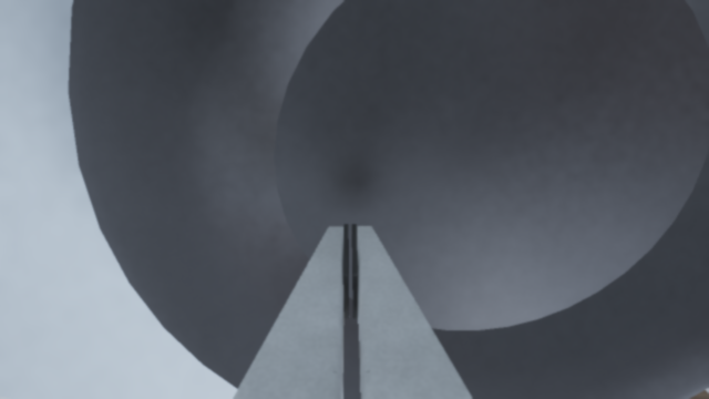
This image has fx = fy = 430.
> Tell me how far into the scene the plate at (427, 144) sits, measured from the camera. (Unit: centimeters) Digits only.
11.5
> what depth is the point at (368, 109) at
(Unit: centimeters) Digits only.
11.1
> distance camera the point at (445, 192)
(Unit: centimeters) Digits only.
12.2
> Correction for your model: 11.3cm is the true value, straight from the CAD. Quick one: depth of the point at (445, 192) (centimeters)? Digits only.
11.3
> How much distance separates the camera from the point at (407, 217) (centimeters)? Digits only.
11.7
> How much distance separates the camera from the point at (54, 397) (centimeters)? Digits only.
15.9
